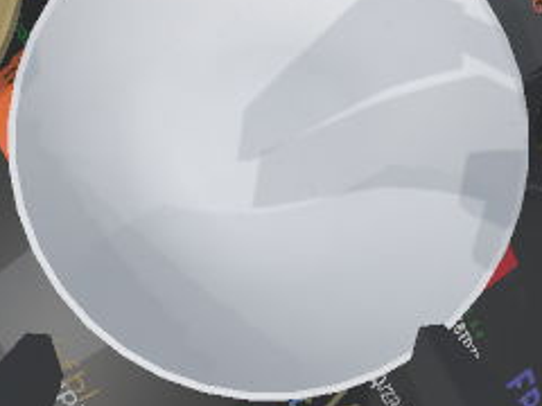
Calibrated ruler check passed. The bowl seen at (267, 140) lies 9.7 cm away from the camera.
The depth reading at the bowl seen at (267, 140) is 9.7 cm.
